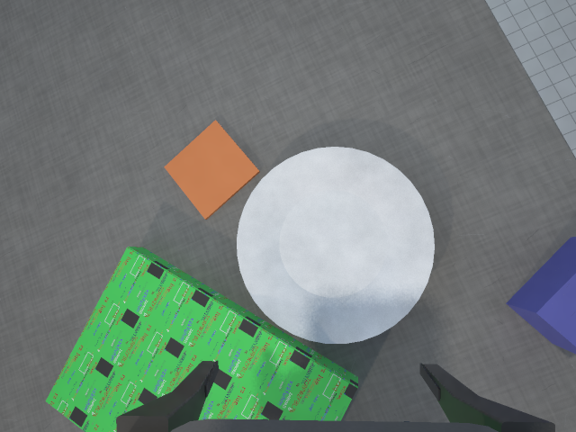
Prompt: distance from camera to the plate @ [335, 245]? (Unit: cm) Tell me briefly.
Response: Maybe 33.5 cm.

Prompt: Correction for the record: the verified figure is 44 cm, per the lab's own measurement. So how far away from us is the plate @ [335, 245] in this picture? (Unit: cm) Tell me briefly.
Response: The answer is 44 cm.

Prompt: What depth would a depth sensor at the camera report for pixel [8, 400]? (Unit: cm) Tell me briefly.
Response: Depth: 50.6 cm.

